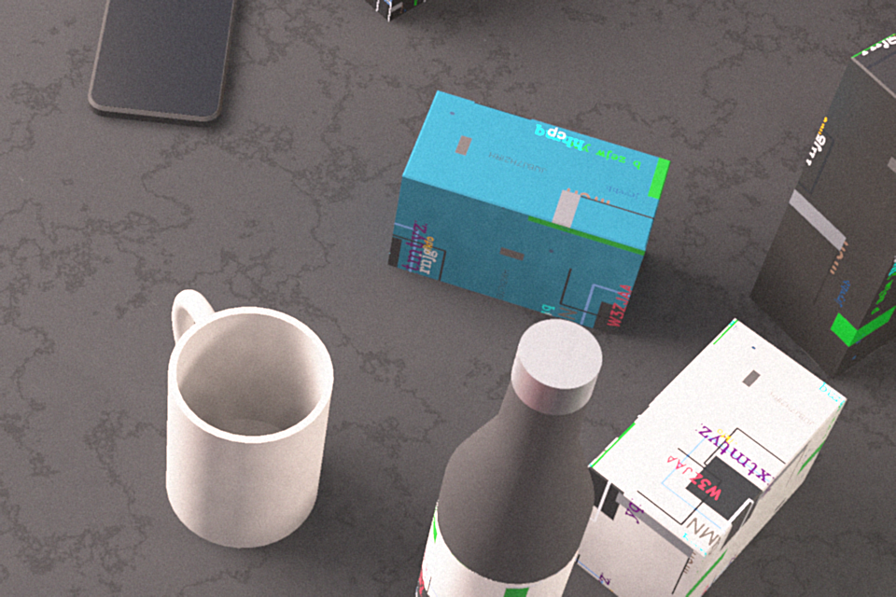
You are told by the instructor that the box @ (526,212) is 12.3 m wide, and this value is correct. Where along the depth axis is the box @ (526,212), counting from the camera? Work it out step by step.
12.3 m can't be right, so I'll go by the picture.
Real size ≈ 12.3 cm
Endpoints: (403, 175), (645, 249)
Size in pixels = √((645 − 403)² + (249 − 175)²) = 253 px
Focal length ≈ 1900 px
Distance from the camera = focal length × real size / size in pixels = 1900 × 12.3 / 253 = 92.4 cm
